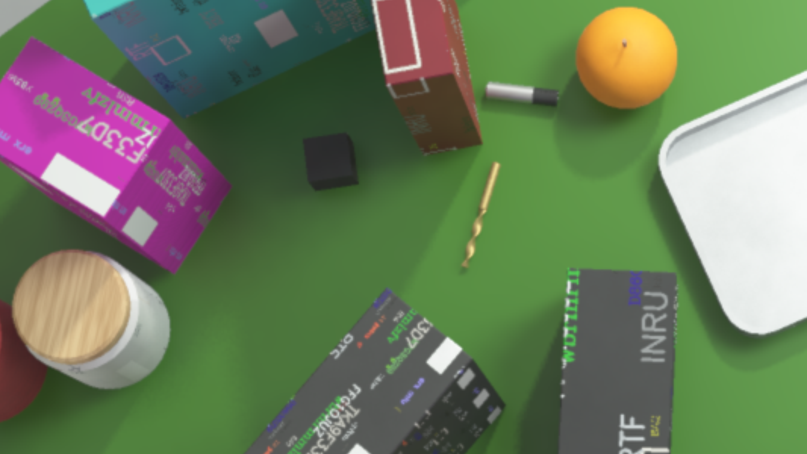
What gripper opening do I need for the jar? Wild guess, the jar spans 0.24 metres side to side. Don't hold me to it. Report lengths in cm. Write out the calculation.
Distance ≈ 132.1 cm
Endpoints: (64, 373), (117, 266)
Apparent span = √((117 - 64)² + (373 - 266)²) = 119 px
Focal length ≈ 2350 px
Physical span = distance × apparent span / focal length = 132.1 × 119 / 2350 = 6.7 cm
